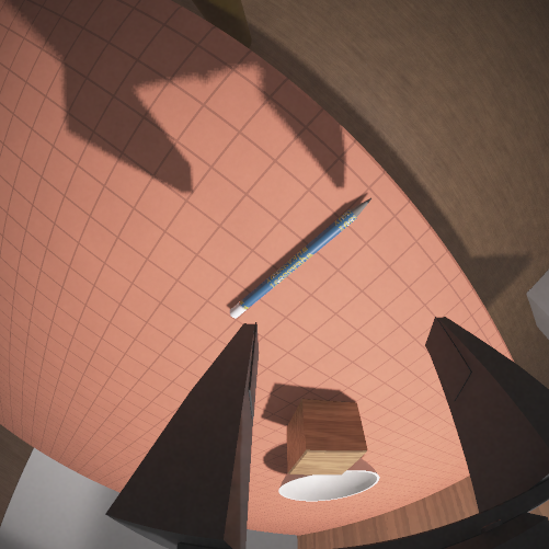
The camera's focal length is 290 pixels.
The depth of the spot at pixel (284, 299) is 193 millimeters.
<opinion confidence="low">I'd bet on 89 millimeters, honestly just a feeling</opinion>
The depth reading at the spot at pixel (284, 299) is 193 millimeters.
